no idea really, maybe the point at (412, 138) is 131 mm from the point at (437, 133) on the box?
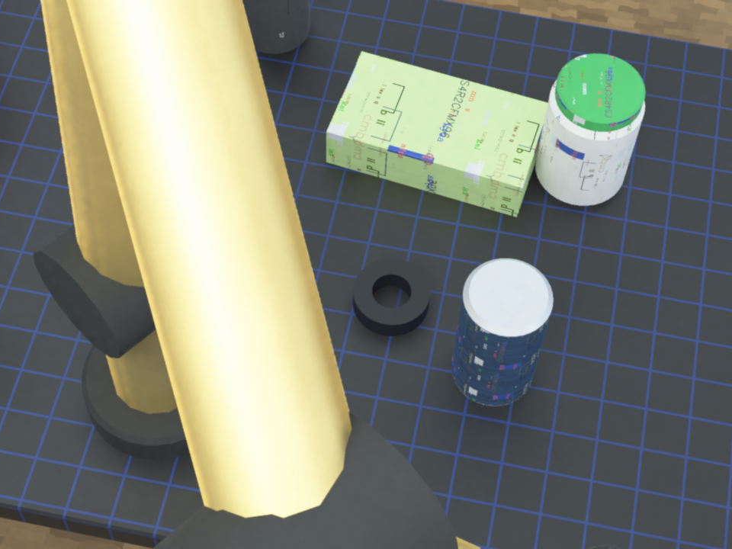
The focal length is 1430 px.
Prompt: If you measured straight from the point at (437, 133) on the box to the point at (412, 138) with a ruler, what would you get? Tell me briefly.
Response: The distance is about 21 mm.

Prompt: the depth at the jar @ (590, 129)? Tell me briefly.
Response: Roughly 1139 mm from the viewpoint.

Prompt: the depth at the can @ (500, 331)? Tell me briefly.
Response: Maybe 1028 mm.

